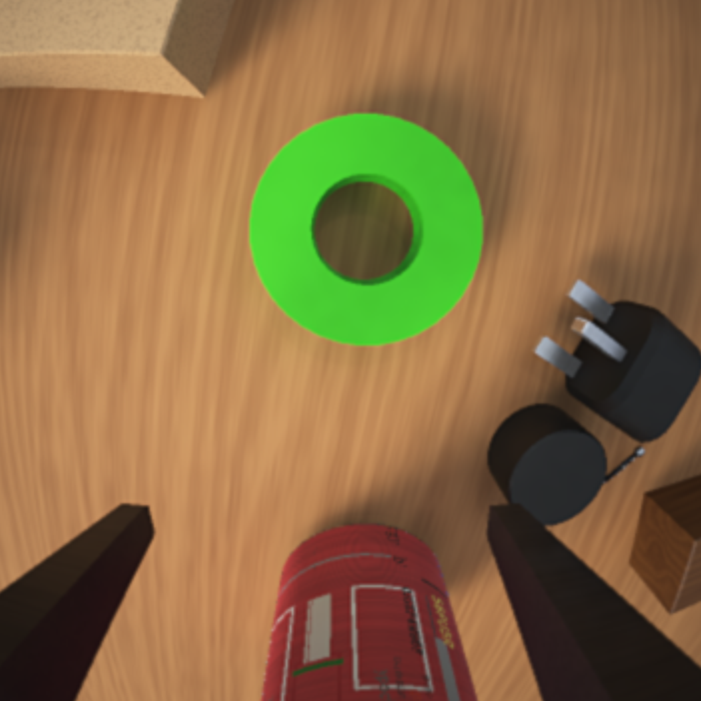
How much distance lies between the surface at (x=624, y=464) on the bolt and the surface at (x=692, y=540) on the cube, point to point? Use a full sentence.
A string stretched from the surface at (x=624, y=464) on the bolt to the surface at (x=692, y=540) on the cube would measure 4.4 cm.
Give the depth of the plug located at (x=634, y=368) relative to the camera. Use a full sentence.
The distance between the lens and the plug located at (x=634, y=368) is 12 cm.
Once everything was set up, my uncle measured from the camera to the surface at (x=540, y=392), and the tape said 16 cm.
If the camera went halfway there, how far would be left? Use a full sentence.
That comes to 8 cm.
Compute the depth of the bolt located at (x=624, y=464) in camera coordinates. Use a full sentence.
The depth of the bolt located at (x=624, y=464) is 16.6 cm.
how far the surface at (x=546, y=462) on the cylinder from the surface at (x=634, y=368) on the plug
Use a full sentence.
A straight line from the surface at (x=546, y=462) on the cylinder to the surface at (x=634, y=368) on the plug would be 4.1 cm long.
